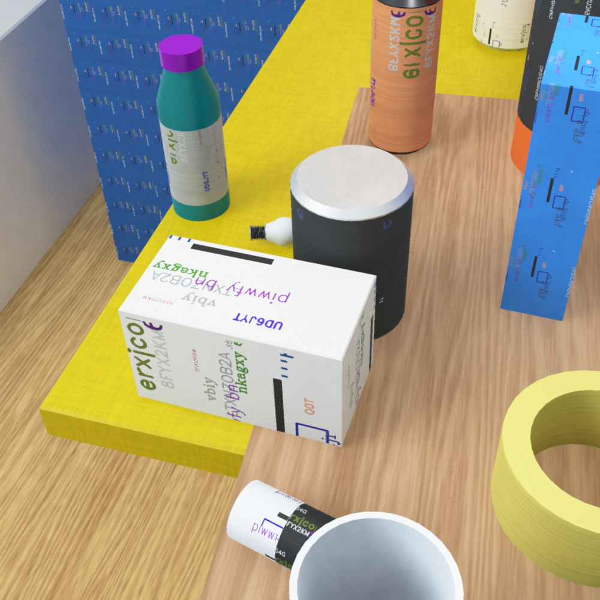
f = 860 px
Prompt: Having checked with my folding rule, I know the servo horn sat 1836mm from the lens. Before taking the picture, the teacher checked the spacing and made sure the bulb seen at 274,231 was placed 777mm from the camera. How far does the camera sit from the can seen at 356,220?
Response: 607mm.

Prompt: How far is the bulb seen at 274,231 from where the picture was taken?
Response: 777mm.

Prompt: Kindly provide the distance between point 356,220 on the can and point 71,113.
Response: 2037mm.

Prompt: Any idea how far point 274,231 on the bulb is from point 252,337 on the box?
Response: 217mm.

